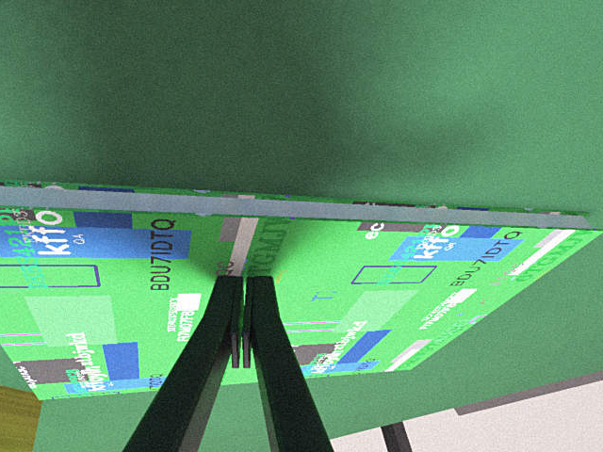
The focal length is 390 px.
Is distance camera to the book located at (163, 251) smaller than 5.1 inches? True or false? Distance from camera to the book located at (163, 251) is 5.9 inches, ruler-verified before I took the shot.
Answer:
False
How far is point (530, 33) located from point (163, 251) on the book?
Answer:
5.6 inches
